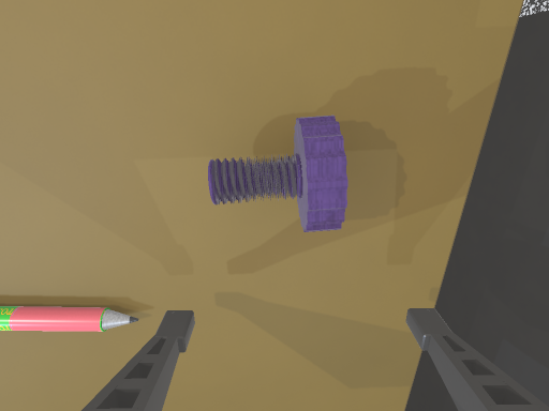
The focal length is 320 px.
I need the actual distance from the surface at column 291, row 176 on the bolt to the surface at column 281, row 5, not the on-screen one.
5.7 centimeters
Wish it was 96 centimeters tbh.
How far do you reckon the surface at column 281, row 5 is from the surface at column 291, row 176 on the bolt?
5.7 centimeters
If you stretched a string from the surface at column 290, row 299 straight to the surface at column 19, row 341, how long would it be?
13 centimeters
